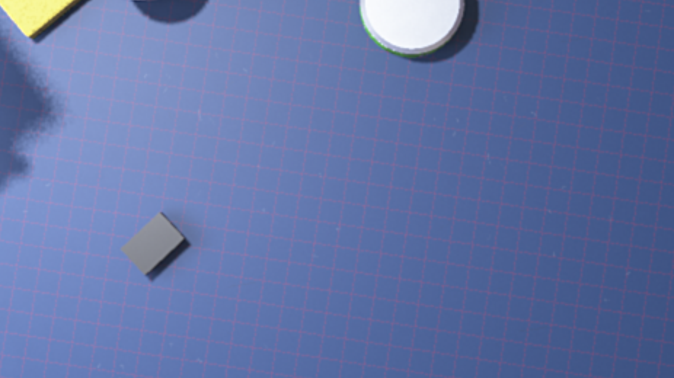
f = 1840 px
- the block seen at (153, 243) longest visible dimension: 0.04 metres.
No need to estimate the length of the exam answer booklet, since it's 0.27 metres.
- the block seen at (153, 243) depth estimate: 1.5 metres.
